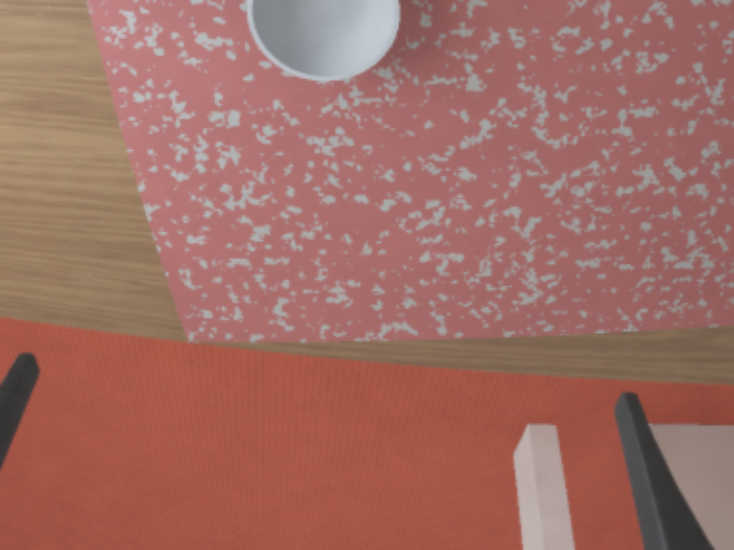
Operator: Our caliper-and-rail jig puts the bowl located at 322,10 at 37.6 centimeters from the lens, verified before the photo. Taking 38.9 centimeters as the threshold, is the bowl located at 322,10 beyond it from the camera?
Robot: no
